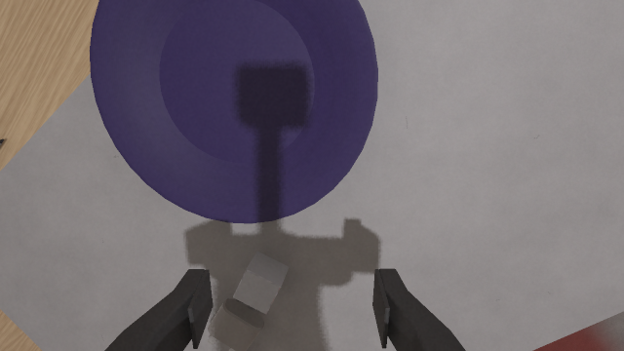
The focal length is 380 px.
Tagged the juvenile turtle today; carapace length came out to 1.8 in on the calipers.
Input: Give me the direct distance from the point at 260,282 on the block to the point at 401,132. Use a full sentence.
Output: A straight line from the point at 260,282 on the block to the point at 401,132 would be 6.5 in long.
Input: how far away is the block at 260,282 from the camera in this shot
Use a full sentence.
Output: The range from the camera to the block at 260,282 is 12.1 in.
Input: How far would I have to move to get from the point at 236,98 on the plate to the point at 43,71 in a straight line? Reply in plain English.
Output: Straight-line distance, the point at 236,98 on the plate to the point at 43,71: 6.7 in.
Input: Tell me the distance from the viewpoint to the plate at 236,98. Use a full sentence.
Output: The distance between the lens and the plate at 236,98 is 11.5 in.
